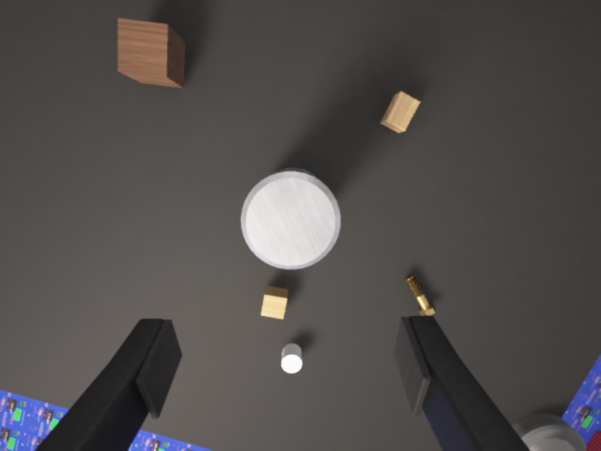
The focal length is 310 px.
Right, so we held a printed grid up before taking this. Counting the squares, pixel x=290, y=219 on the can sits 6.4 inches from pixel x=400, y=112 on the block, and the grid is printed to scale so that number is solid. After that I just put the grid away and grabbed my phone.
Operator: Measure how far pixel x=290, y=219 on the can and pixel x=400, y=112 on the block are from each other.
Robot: 6.4 inches
